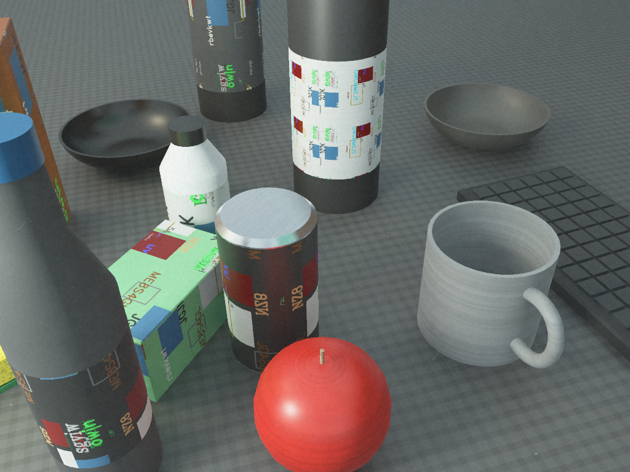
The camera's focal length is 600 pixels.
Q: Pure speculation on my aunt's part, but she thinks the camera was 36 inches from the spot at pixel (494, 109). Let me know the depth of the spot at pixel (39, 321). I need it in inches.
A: 10.6
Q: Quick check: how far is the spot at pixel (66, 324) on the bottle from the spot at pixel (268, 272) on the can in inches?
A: 5.1
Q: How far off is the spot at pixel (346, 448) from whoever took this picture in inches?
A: 12.9
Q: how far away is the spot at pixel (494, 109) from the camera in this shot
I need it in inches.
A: 29.7
